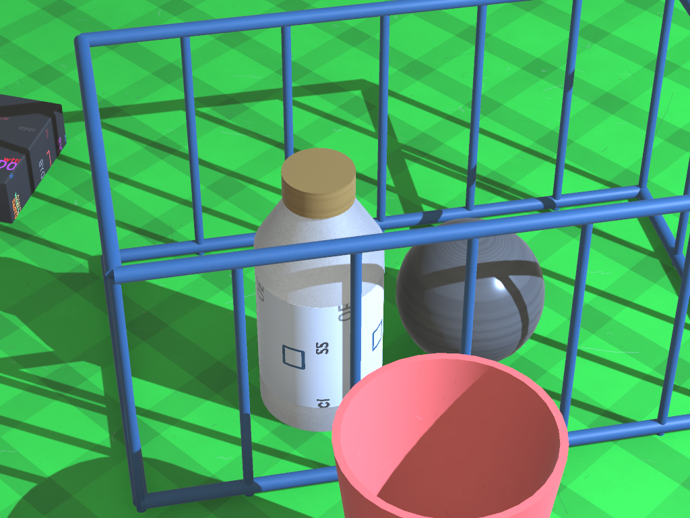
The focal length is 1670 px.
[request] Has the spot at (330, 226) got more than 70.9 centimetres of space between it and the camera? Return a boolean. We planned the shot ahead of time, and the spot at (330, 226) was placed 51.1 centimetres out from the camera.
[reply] False
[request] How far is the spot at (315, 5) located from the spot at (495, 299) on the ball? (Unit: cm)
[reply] 25.3
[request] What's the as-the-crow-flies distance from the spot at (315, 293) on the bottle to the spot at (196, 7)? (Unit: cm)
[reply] 27.5
